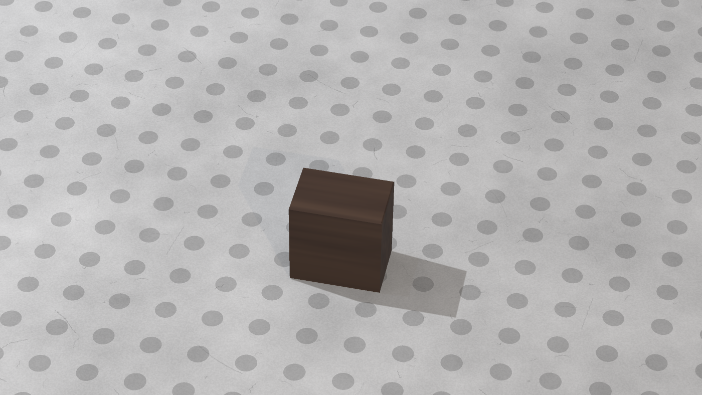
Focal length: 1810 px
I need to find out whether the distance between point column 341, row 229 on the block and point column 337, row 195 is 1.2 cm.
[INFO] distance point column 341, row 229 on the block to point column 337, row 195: 1.6 cm.
